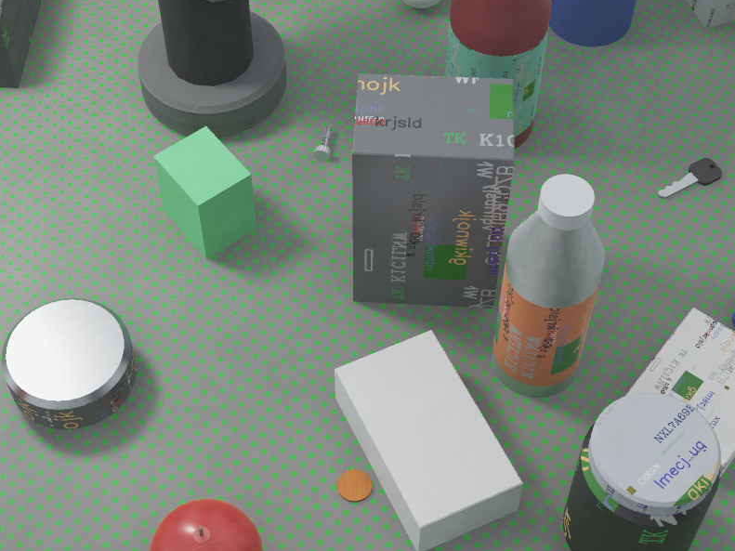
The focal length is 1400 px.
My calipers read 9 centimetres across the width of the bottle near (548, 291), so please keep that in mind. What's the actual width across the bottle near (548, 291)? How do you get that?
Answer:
Physical span ≈ 9.0 cm (from the question)
No estimate is needed, so the answer is 9.0 cm.
